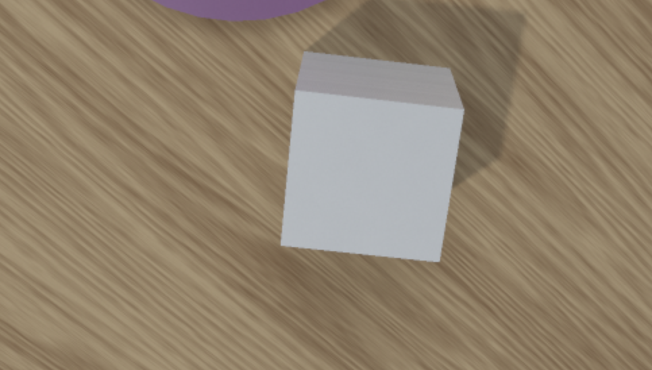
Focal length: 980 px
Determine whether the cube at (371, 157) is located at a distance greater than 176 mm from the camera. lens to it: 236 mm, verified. yes
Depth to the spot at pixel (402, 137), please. 234 mm
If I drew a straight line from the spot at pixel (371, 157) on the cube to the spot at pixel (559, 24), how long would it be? 69 mm
